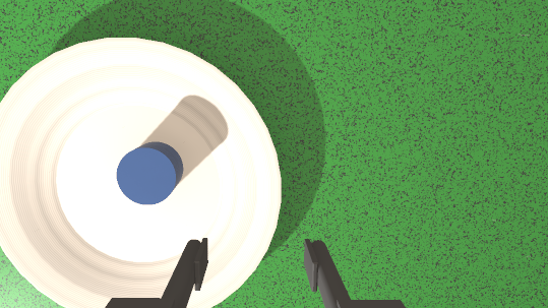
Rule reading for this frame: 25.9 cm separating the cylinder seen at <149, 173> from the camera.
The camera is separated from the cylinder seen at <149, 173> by 25.9 cm.
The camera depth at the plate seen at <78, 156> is 28.2 cm.
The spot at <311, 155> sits 30.1 cm from the camera.
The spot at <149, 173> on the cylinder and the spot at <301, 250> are 15.5 cm apart.
